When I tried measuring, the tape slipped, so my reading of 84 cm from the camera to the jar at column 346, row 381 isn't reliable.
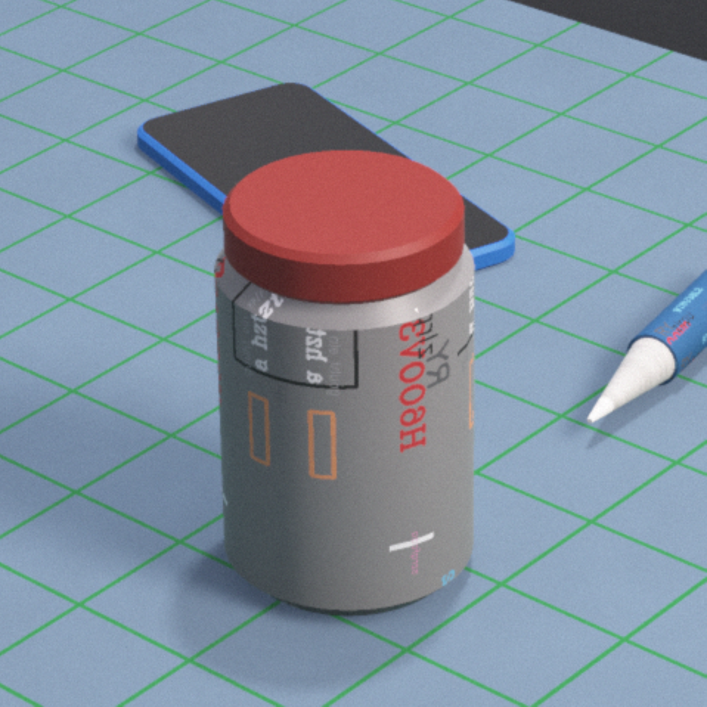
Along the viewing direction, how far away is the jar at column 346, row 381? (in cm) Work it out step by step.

Physical span: about 12.7 cm
Edges: (344, 151), (344, 614)
Span in the image = 614 - 151 = 463 px
Focal length: about 3390 px
Depth = focal length * physical span / span in the image = 3390 * 12.7 / 463 = 93.0 cm
